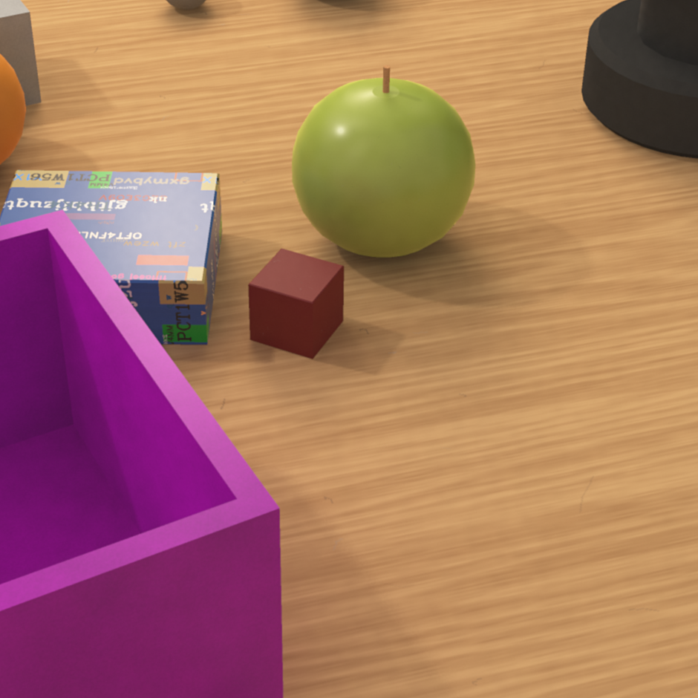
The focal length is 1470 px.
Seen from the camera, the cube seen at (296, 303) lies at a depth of 50.9 cm.
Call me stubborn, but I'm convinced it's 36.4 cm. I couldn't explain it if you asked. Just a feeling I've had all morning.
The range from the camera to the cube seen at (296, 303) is 50.9 cm.
